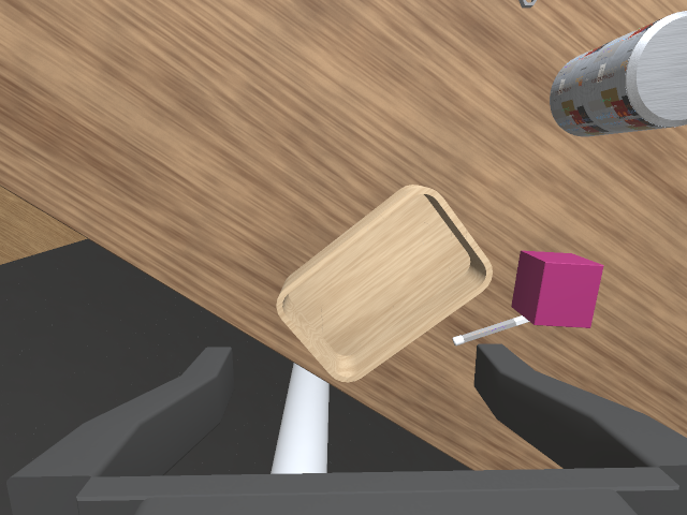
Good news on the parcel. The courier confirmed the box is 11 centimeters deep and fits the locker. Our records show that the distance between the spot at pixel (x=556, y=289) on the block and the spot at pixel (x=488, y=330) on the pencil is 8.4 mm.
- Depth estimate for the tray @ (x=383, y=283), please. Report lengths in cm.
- 42 centimeters
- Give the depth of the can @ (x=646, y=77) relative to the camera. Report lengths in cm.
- 28 centimeters
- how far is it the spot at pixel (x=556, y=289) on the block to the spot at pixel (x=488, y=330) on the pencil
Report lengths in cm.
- Roughly 8.4 centimeters. The 8.4 mm figure must have the wrong number or unit.
